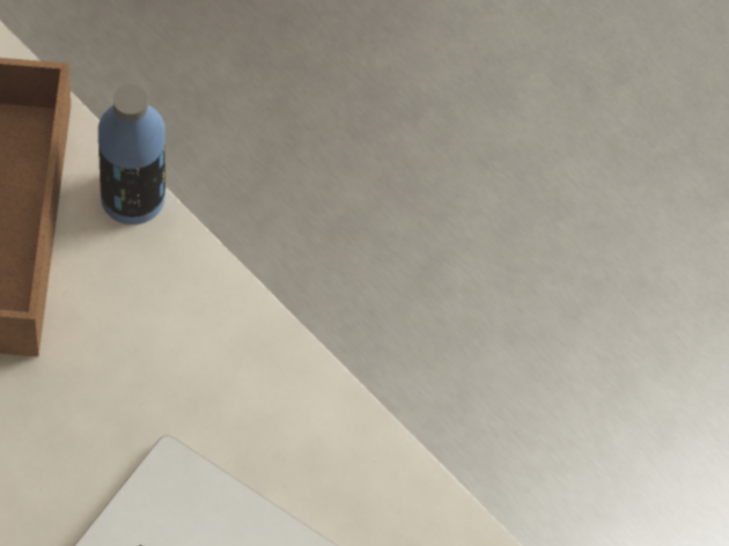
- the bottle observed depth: 2.71m
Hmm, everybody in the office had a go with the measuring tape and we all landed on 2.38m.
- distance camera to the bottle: 2.38m
